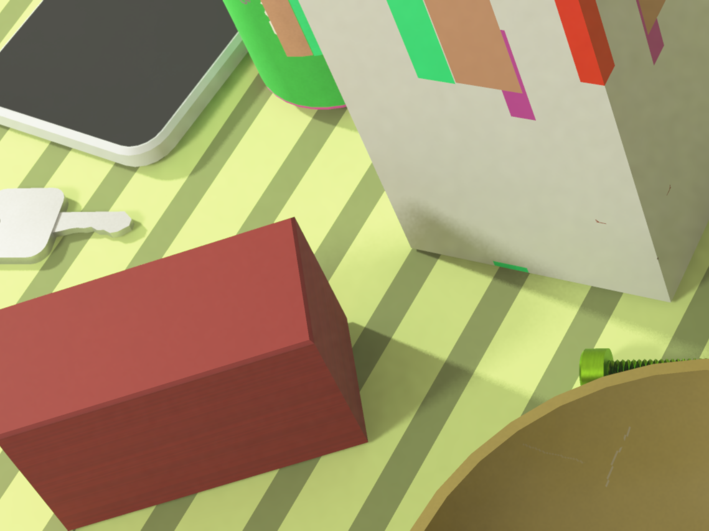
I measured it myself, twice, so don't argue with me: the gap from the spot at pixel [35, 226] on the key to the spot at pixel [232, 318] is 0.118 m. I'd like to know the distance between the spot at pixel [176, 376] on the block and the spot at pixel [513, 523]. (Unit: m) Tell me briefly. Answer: Straight line: 0.084 m.
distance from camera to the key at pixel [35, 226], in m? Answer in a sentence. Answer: That's 0.562 m.
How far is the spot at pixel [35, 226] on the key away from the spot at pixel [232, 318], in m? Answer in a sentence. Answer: No need to estimate: it's 0.118 m.
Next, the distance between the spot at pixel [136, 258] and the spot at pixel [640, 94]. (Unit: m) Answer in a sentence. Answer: It comes to 0.166 m.
